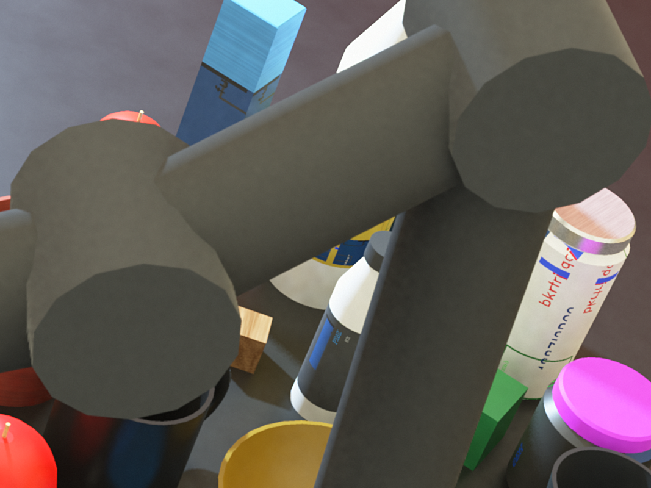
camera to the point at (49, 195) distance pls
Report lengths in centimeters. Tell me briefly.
About 89.2 cm.
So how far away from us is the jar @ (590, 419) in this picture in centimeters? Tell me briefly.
Maybe 151 cm.
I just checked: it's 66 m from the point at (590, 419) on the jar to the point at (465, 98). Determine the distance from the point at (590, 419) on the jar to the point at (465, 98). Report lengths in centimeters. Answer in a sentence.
It looks closer to 66.3 cm, so I'd double-check that 66 m.
